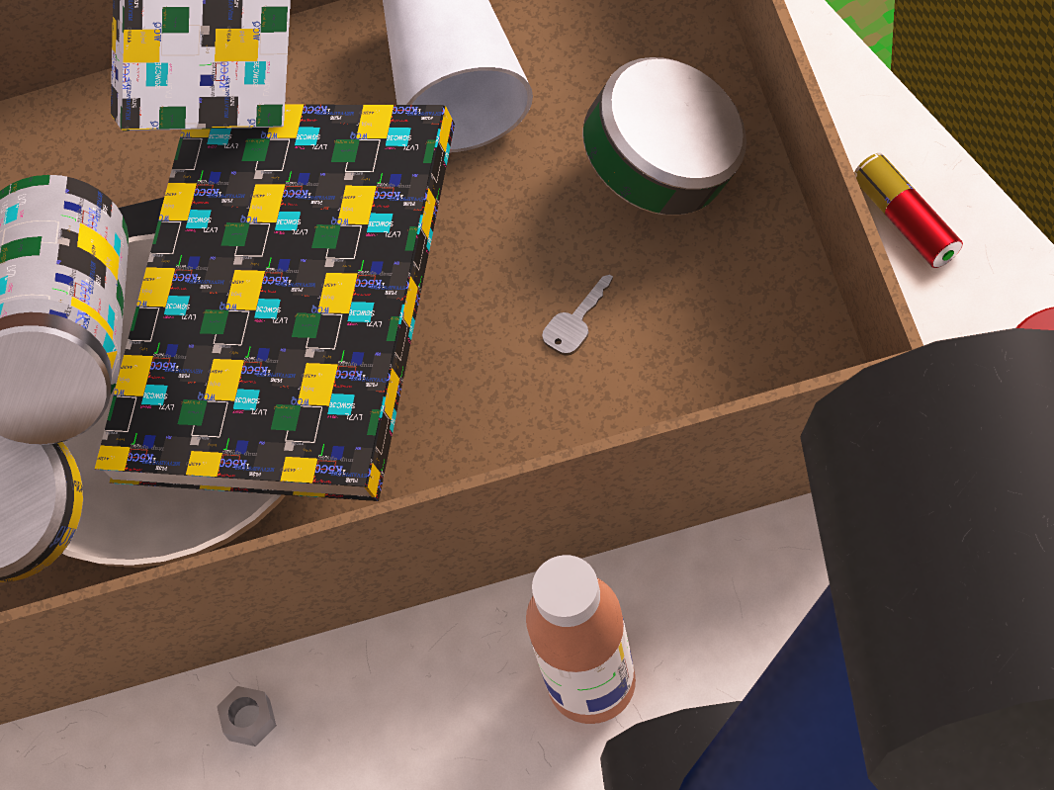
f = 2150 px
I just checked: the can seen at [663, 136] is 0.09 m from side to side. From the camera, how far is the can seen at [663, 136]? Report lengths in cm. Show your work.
True size = 9.0 cm (given)
Opposite edges: (600, 92), (727, 181)
Size in the image = √((727 − 600)² + (181 − 92)²) = 155 px
Distance from the camera = focal length × true size ÷ size in the image = 2150 × 9.0 ÷ 155 = 124.8 cm
